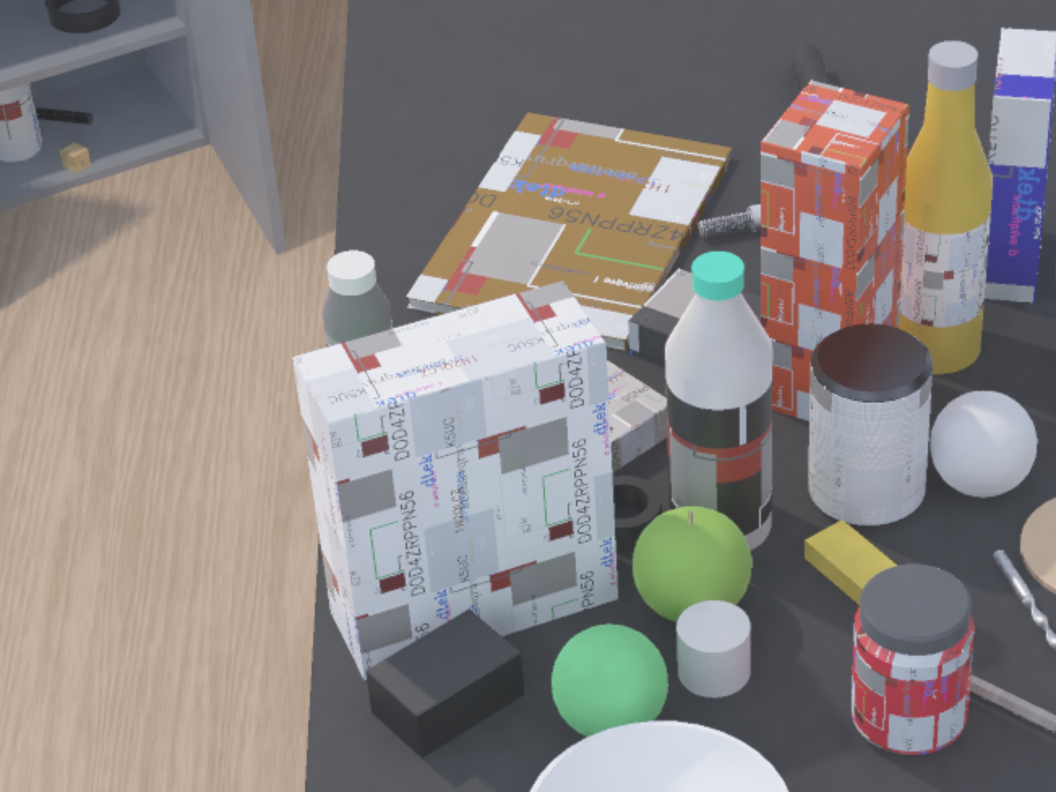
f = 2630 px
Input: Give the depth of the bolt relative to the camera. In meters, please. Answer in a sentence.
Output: Seen from the camera, the bolt lies at a depth of 1.87 m.
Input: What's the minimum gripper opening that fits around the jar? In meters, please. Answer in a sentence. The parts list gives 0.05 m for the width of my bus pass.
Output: The physical width of the jar comes out to 0.06 m.
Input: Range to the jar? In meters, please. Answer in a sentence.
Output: The camera is separated from the jar by 1.45 m.
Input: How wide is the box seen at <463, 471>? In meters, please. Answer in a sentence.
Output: In reality, the box seen at <463, 471> is 0.17 m wide.
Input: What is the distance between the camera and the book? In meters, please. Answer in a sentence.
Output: The distance between the lens and the book is 1.88 m.
